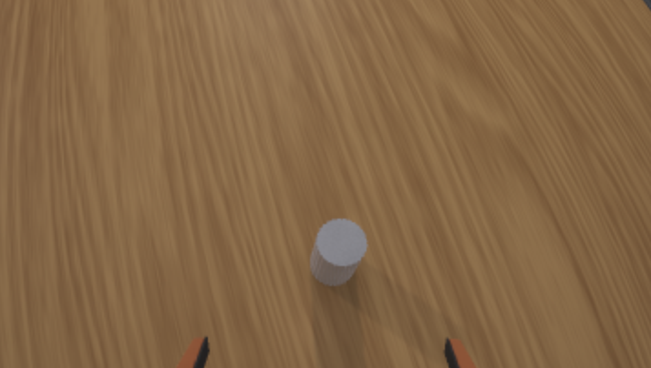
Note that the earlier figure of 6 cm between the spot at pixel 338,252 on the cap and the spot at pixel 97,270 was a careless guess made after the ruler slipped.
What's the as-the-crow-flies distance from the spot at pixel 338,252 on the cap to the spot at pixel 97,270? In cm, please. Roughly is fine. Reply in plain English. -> Close to 10 cm.
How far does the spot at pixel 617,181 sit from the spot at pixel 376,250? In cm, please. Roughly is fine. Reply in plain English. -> Roughly 15 cm.
